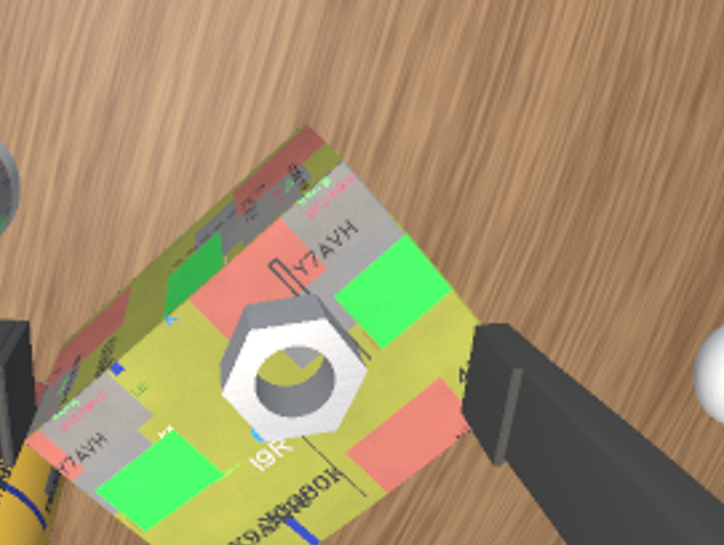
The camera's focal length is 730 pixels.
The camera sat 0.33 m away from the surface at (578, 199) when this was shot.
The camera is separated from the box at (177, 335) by 0.22 m.
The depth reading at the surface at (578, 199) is 0.33 m.
